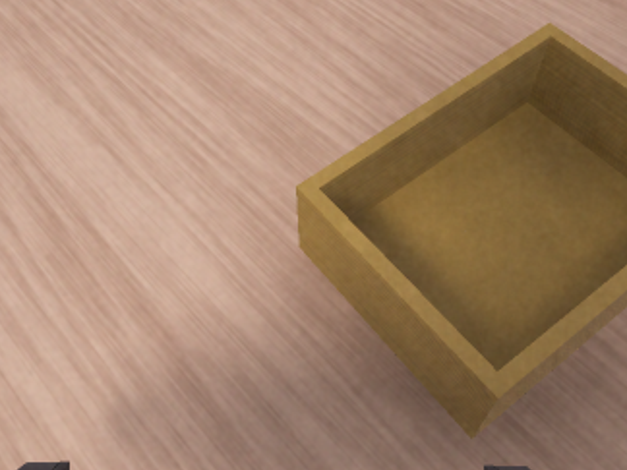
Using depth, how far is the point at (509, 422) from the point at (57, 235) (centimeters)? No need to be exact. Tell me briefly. About 14 cm apart.
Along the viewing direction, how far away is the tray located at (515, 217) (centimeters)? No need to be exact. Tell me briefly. About 22 cm from the camera.
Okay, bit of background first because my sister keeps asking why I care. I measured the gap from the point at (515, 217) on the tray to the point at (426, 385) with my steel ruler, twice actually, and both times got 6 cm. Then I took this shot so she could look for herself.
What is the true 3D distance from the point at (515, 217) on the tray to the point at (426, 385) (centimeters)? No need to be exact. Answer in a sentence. It comes to 6 cm.
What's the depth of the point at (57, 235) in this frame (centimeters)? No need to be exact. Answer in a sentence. The depth is 22 cm.
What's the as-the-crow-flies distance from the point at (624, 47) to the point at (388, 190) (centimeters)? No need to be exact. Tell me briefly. 11 cm
